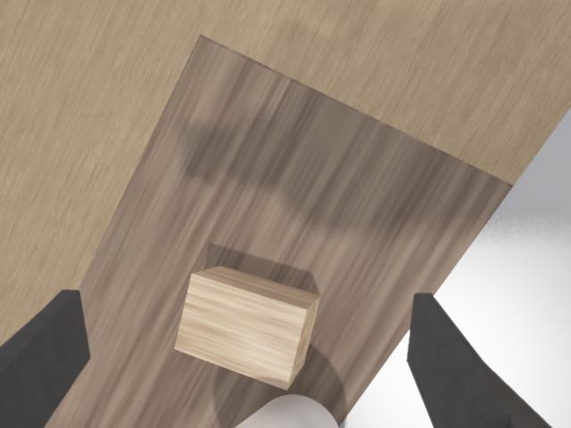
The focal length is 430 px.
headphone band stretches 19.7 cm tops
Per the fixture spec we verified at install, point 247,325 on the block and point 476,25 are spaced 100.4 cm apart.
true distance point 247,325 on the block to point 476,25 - 100.4 cm
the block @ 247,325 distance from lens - 22.1 cm
